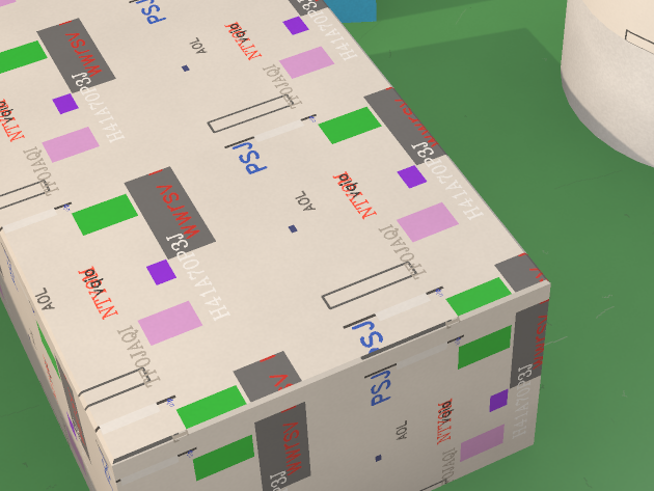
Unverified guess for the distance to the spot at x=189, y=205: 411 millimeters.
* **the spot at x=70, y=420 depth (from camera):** 347 millimeters
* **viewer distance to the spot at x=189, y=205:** 344 millimeters
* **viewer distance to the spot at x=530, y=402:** 355 millimeters
